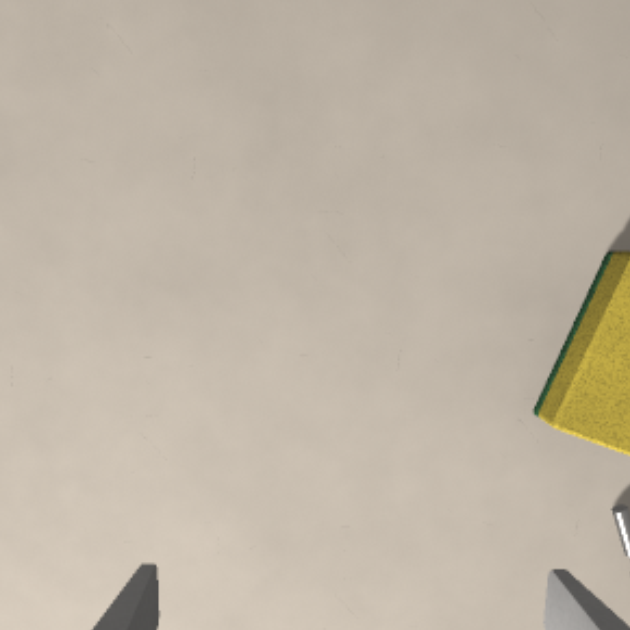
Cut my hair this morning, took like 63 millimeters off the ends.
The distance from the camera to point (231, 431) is 353 millimeters.
